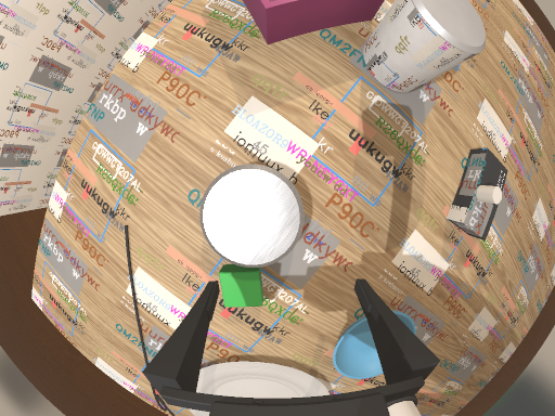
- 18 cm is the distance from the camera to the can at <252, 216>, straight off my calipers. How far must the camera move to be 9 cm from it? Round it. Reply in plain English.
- Going by the figure you gave, it's 9 cm.
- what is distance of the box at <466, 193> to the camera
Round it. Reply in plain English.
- It's 20 cm away.
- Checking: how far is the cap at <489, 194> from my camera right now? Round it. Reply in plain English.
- That's 16 cm.
